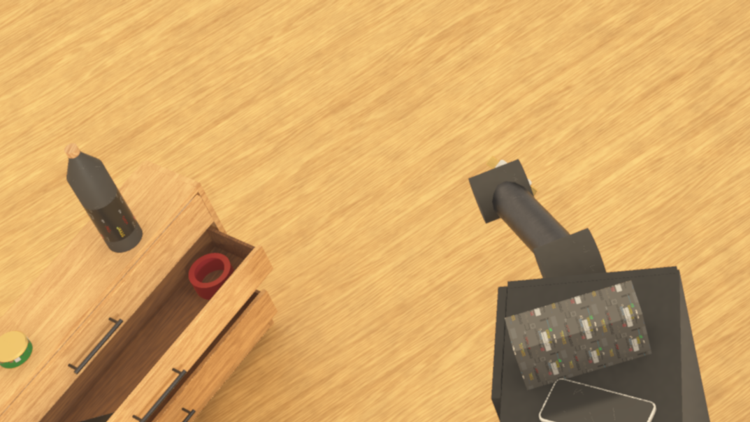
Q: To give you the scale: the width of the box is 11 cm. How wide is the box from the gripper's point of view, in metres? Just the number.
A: 0.11
